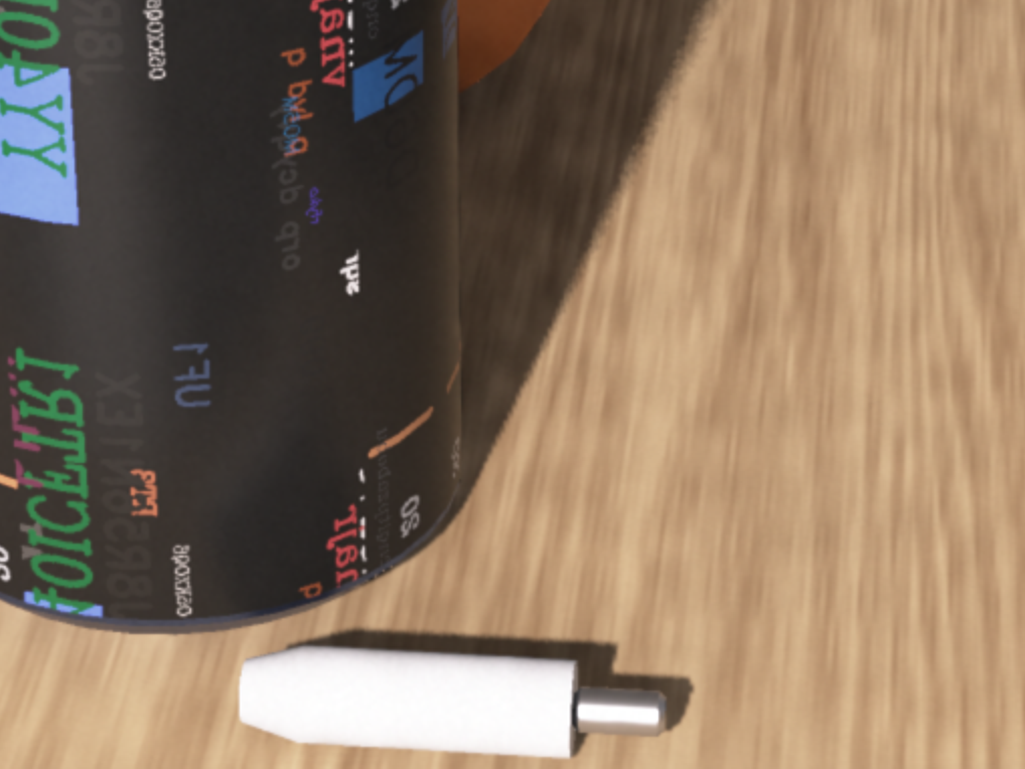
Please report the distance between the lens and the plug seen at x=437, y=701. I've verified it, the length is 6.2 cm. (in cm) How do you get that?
Physical span ≈ 6.2 cm (your figure)
Edge pixels: (240, 690), (666, 714)
Span in pixels = √((666 - 240)² + (714 - 690)²) = 427 px
Focal length ≈ 4140 px
Distance from the camera = focal length · physical span / span in pixels = 4140 · 6.2 / 427 = 60.1 cm
